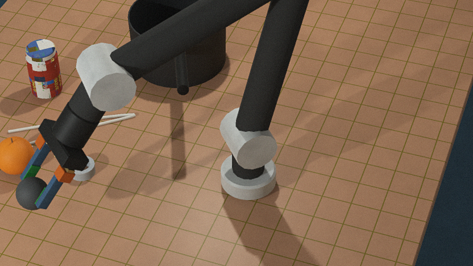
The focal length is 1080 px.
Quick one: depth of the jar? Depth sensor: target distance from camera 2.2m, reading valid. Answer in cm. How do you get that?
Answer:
Depth ≈ 220.0 cm (given)
There's nothing to calculate: the depth is 220.0 cm.
